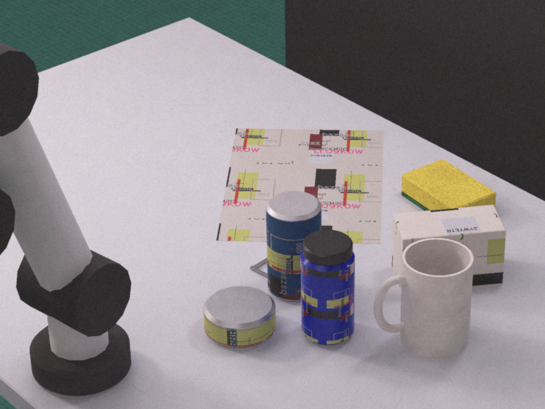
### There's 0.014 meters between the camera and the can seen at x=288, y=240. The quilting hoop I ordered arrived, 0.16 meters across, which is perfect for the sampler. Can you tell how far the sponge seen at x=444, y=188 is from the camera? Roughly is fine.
around 2.2 meters

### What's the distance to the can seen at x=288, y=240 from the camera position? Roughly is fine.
Roughly 2 meters. The 0.014 meters figure must have the wrong number or unit.

